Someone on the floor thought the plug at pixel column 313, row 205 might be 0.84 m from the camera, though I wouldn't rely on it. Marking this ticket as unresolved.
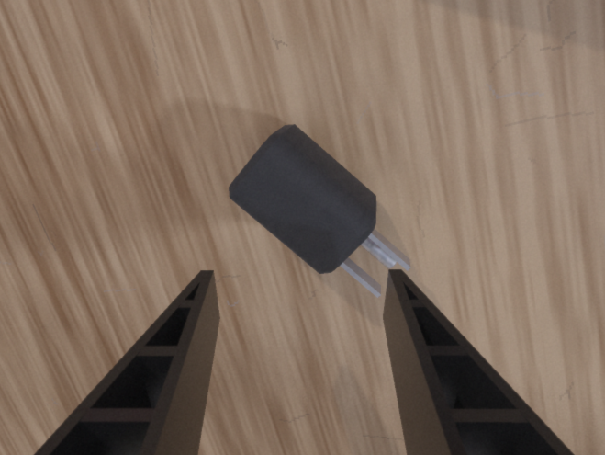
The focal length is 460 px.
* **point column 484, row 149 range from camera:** 0.15 m
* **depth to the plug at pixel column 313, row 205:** 0.13 m
